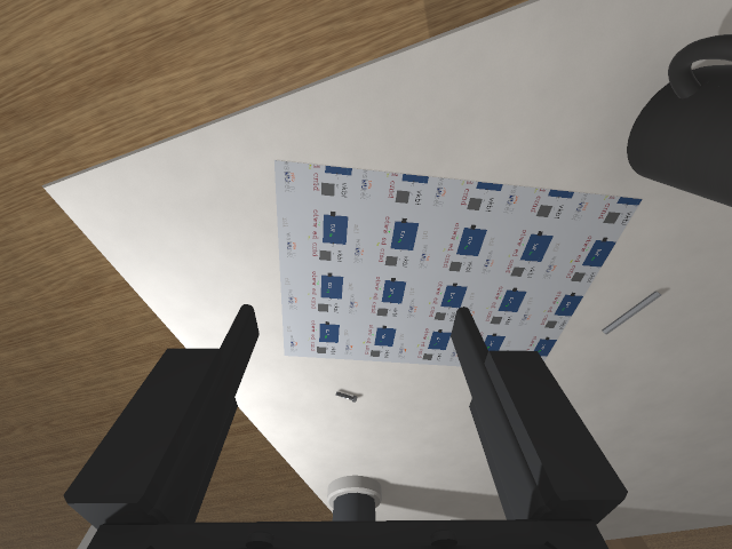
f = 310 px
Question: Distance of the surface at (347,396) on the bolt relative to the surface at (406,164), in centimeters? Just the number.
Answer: 27.8

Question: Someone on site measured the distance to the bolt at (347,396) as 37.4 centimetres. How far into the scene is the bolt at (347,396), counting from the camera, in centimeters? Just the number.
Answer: 37.4

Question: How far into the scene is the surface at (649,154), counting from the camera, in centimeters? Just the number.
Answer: 21.2

